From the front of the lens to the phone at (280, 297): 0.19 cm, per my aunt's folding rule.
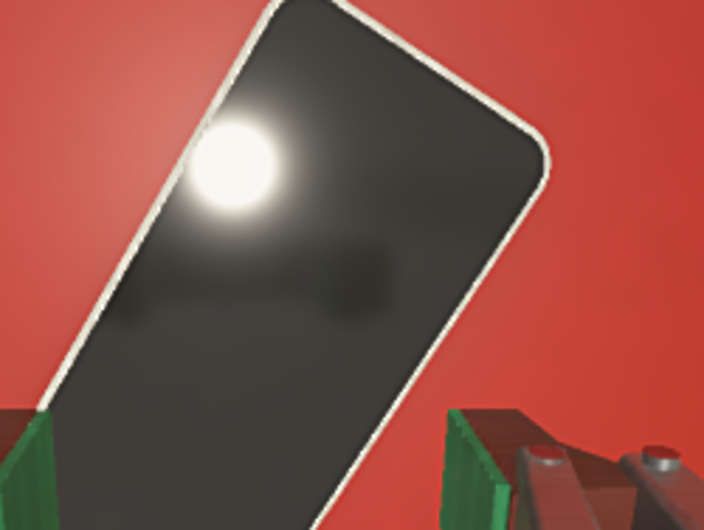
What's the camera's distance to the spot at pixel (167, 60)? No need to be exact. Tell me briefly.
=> 0.18m.
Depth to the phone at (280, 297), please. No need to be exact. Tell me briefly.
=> I think there's been a mix-up: it looks like 0.19m, not 0.19 cm.
